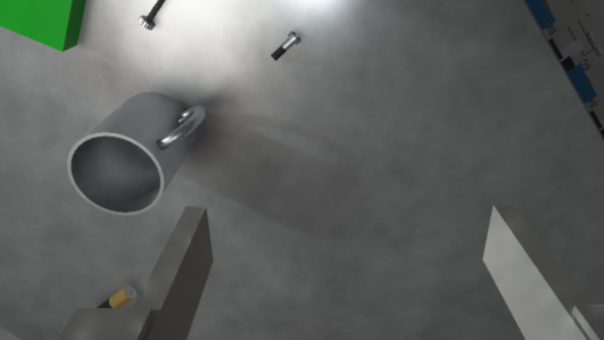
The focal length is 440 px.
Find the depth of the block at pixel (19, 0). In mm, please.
378 millimetres, roughly.

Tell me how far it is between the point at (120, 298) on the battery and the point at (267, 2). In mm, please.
About 399 millimetres.

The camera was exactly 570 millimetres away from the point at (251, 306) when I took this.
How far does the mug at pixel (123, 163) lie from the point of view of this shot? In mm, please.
The camera is 441 millimetres from the mug at pixel (123, 163).

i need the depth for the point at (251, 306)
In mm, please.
That's given as 570 millimetres.

